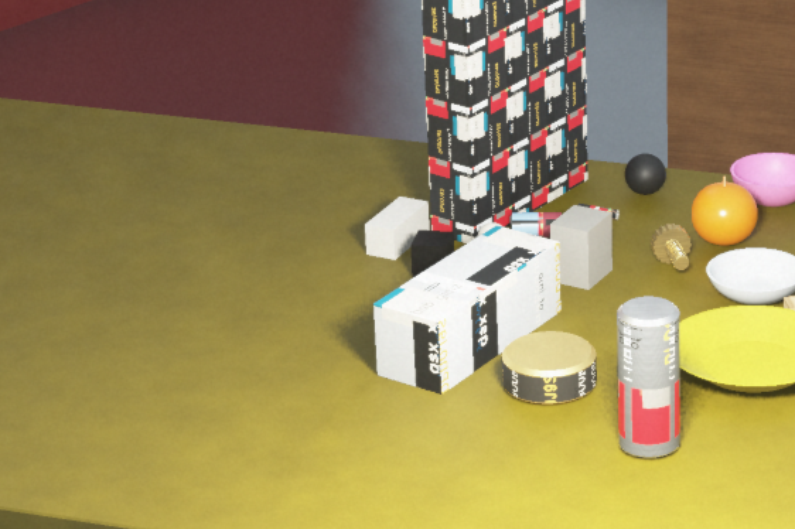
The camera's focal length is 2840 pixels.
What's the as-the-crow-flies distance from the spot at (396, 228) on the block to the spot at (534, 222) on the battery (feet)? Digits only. 0.5
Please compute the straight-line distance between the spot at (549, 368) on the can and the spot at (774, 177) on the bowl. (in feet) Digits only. 1.7
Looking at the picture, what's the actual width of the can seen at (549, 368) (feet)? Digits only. 0.3
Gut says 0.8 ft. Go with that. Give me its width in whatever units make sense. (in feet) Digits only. 0.3
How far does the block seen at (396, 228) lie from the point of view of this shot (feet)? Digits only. 9.2
